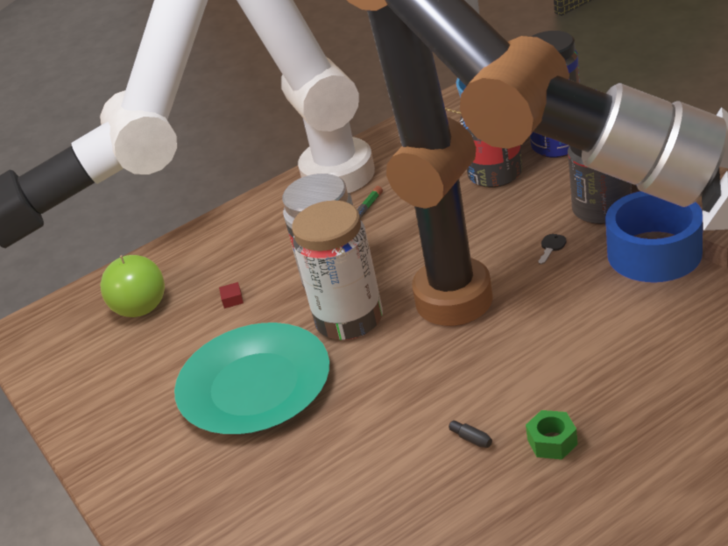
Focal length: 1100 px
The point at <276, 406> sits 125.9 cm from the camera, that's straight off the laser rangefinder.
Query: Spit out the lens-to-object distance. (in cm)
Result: 125.9 cm
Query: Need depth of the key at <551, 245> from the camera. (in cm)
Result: 140.5 cm
